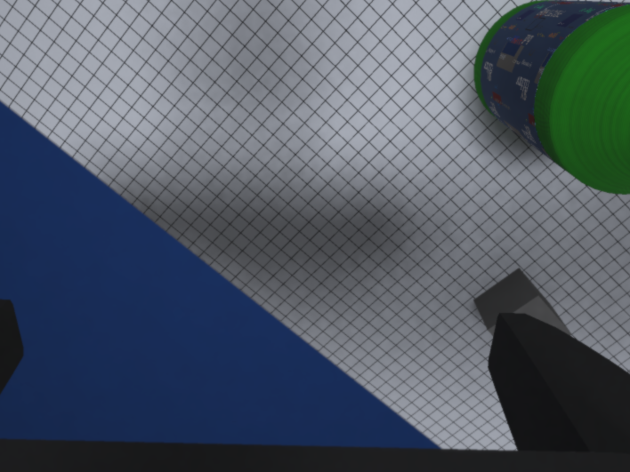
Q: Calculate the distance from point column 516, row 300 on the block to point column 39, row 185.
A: 1086 millimetres
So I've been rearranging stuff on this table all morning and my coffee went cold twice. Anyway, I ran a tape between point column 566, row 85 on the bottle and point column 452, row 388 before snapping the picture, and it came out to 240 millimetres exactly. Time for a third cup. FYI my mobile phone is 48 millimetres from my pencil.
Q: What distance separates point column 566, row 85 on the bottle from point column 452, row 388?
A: 240 millimetres
